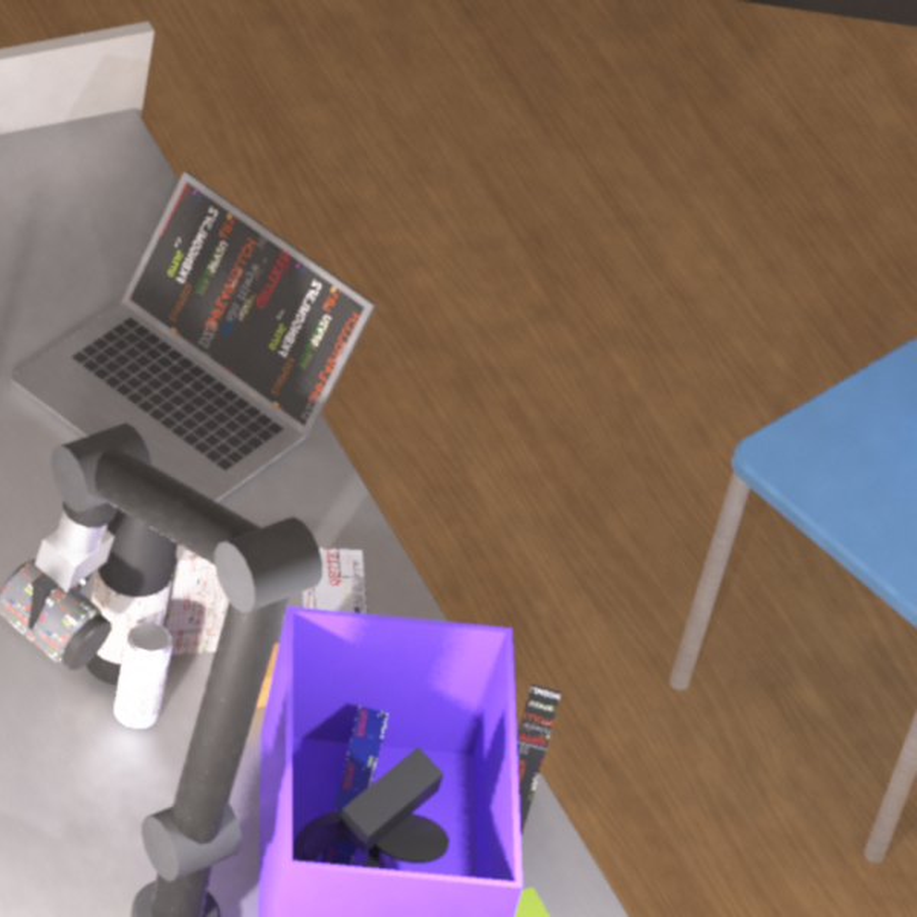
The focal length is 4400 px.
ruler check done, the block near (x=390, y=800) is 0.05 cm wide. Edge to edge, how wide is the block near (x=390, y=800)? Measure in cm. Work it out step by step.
0.05 cm can't be right, so I'll go by the picture.
Distance from the camera: about 484.7 cm
Endpoints: (376, 782), (405, 817)
Span in pixels = sqrt((405 - 376)^2 + (817 - 782)^2) = 45 px
True span = distance from the camera * span in pixels / focal length = 484.7 * 45 / 4400 = 5.0 cm
